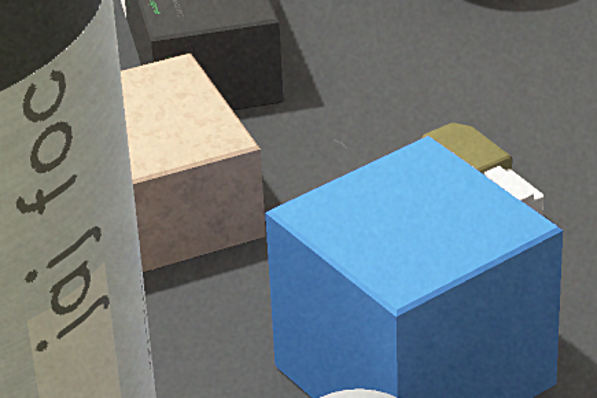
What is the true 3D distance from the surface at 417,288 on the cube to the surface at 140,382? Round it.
roughly 8 cm
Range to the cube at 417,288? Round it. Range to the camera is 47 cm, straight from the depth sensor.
47 cm
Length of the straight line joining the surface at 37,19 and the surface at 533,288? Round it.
roughly 18 cm
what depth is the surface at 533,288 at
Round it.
roughly 49 cm
